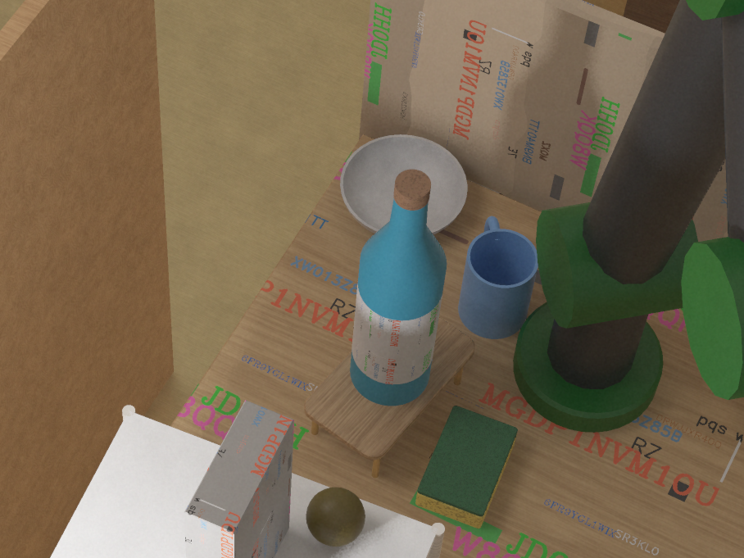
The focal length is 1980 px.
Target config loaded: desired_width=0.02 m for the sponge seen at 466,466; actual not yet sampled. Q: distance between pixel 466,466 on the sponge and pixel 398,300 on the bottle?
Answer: 0.23 m or so.
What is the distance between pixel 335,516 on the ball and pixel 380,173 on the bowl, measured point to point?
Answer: It's about 0.66 m.
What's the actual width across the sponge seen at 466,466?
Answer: Around 0.07 m, I'd say.
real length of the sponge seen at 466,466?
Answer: 0.11 m, roughly.
